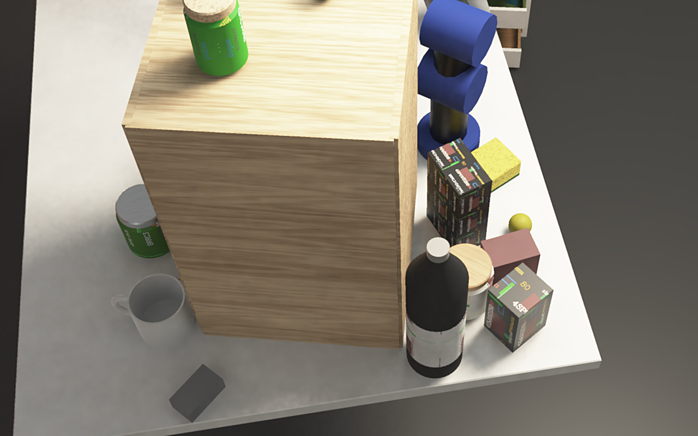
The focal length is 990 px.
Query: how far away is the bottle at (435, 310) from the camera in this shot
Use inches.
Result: 53
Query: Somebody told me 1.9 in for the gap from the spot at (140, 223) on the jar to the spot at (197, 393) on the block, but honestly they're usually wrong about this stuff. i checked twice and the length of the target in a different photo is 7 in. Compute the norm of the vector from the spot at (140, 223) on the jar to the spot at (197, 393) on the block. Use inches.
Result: 11.6
